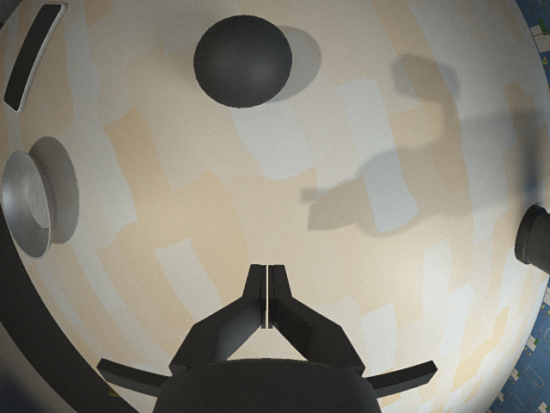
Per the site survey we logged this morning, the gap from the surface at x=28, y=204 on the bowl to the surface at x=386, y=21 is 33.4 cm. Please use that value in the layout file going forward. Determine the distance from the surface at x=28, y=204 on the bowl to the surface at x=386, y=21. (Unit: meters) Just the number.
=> 0.334
